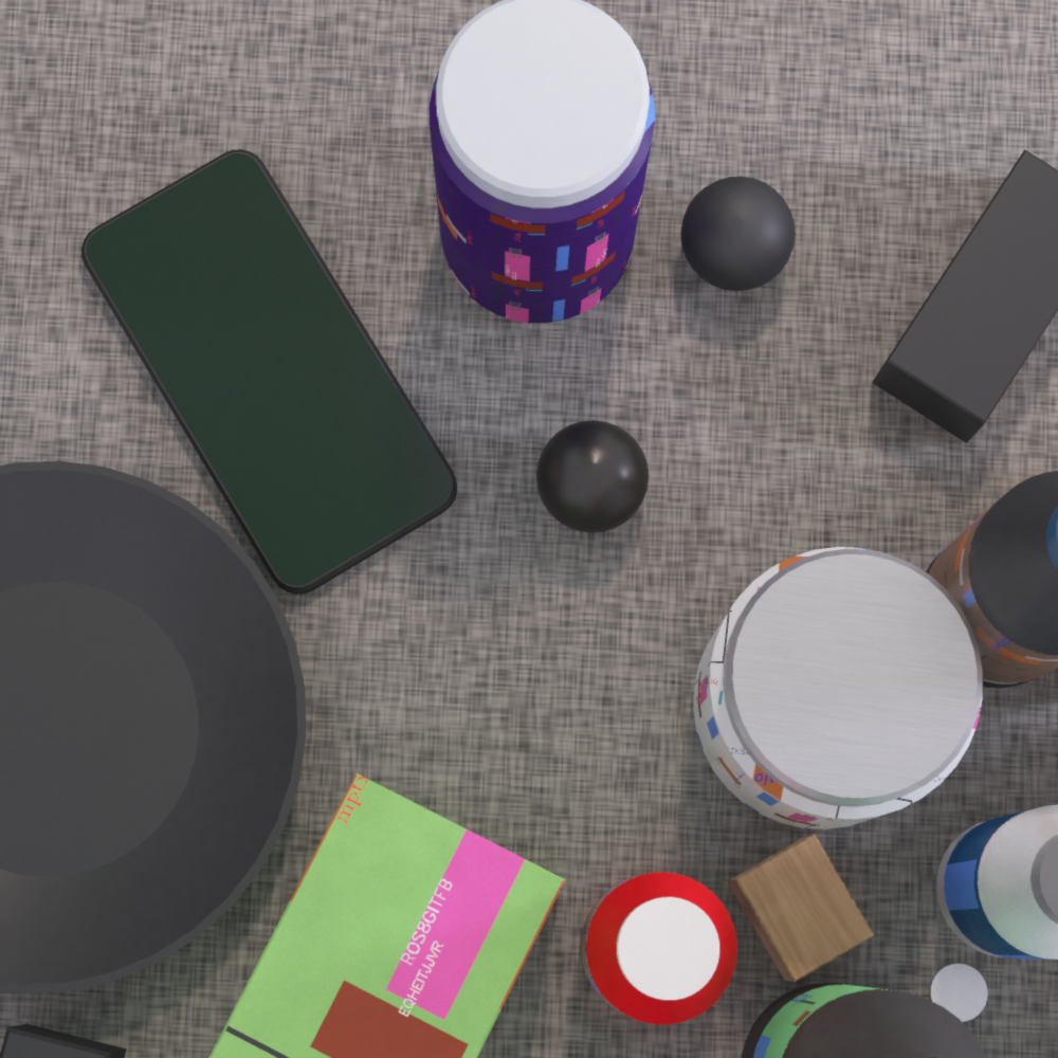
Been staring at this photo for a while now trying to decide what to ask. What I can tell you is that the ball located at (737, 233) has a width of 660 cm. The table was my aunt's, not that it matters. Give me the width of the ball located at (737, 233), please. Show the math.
660 cm can't be right, so I'll go by the picture.
Depth ≈ 85.1 cm
Edges: (687, 259), (788, 208)
Apparent size = sqrt((788 - 687)^2 + (259 - 208)^2) = 113 px
Focal length ≈ 2470 px
Actual size = depth * apparent size / focal length = 85.1 * 113 / 2470 = 3.9 cm
